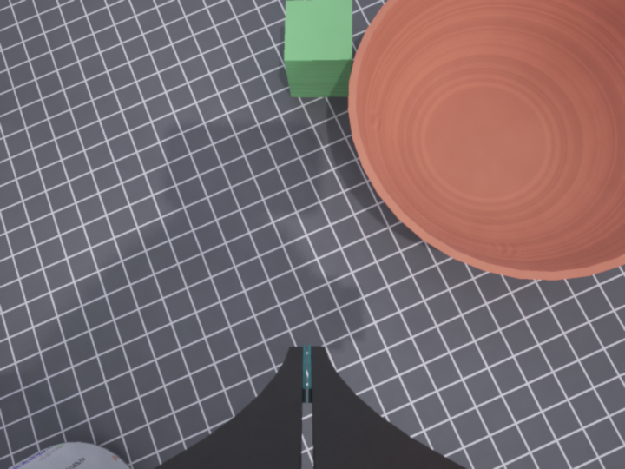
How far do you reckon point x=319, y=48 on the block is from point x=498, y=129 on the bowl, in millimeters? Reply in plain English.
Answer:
That's roughly 97 mm.
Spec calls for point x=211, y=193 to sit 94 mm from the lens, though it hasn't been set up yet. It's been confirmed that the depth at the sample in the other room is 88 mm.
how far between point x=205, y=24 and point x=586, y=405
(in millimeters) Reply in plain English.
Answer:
roughly 270 mm
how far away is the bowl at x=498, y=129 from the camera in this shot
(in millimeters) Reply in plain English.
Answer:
About 175 mm from the camera.
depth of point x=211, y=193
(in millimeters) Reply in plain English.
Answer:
I'd estimate 181 mm.
